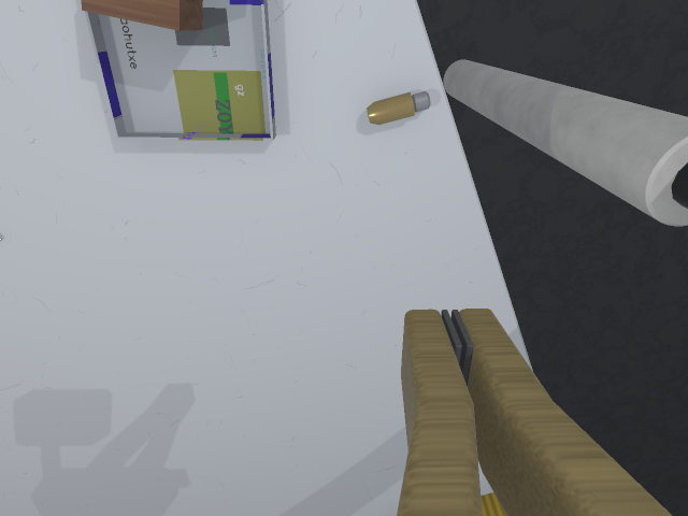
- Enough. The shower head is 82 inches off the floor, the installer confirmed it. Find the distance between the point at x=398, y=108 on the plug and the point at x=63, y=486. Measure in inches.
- 26.4 inches.
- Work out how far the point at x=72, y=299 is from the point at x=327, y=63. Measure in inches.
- 13.8 inches.
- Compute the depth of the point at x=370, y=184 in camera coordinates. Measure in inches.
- 15.1 inches.
